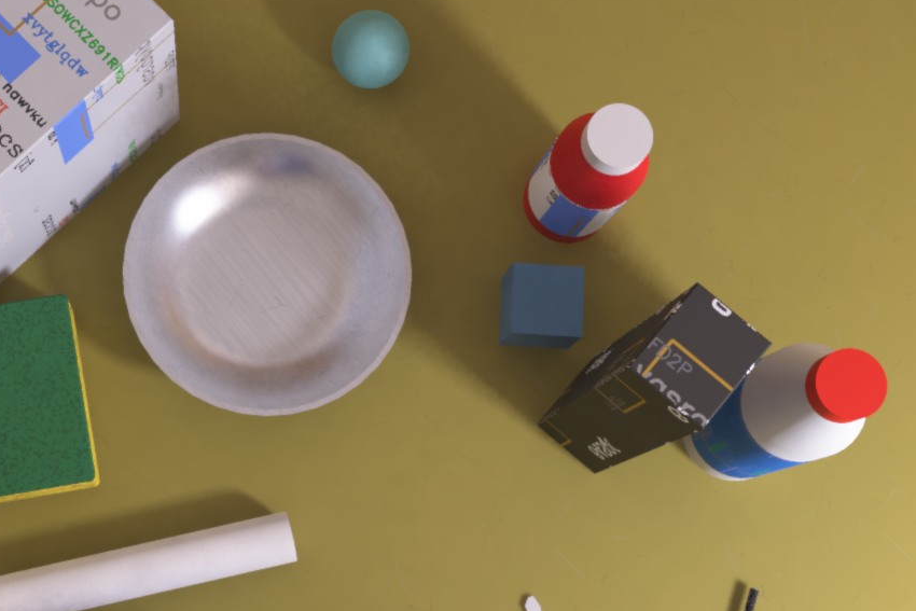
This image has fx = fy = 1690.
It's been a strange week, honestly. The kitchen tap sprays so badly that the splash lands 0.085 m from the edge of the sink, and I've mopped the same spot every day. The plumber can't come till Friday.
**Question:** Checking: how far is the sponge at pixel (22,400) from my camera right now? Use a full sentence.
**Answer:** The camera is separated from the sponge at pixel (22,400) by 0.818 m.

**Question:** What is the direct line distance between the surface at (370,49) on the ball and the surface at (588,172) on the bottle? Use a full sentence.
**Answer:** Between the surface at (370,49) on the ball and the surface at (588,172) on the bottle, the distance is 0.138 m.

